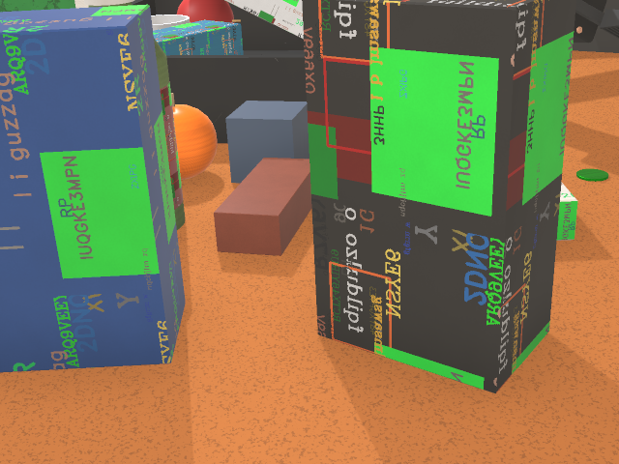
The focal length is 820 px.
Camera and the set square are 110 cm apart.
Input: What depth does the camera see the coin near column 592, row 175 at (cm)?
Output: around 60.1 cm
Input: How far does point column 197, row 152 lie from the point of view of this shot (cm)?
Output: around 61.3 cm
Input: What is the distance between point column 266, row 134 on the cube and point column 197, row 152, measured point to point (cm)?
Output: around 5.4 cm
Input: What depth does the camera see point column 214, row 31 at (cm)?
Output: around 80.1 cm
